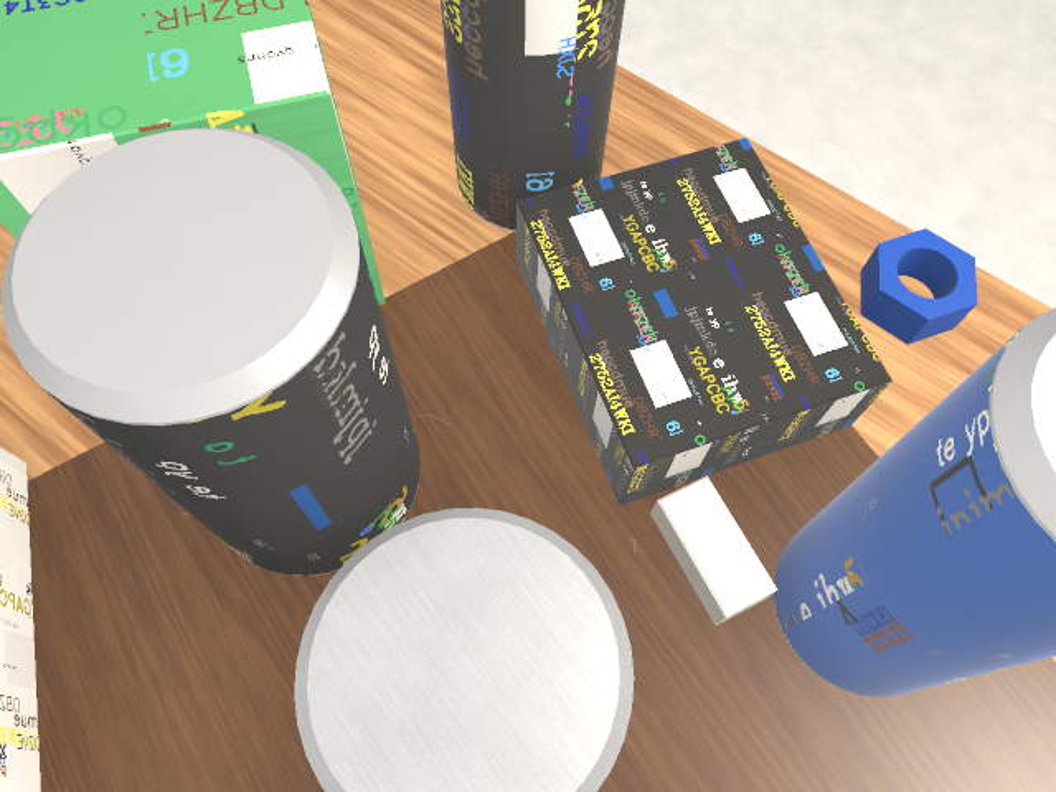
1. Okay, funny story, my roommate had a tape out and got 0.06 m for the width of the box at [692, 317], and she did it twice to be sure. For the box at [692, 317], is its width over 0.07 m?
No.
